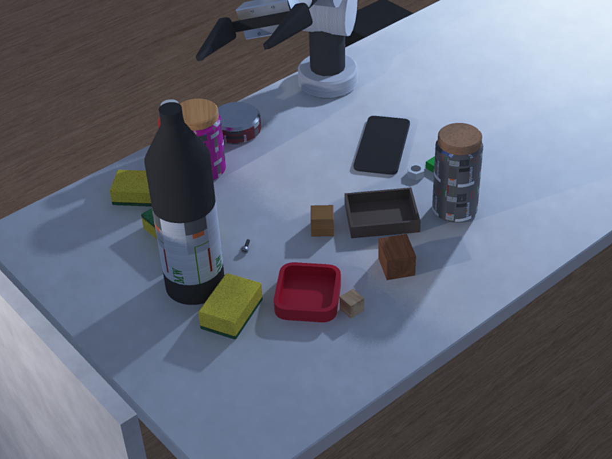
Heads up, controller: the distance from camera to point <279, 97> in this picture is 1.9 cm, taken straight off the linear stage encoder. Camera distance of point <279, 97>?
It looks closer to 1.93 meters, so I'd double-check that 1.9 cm.

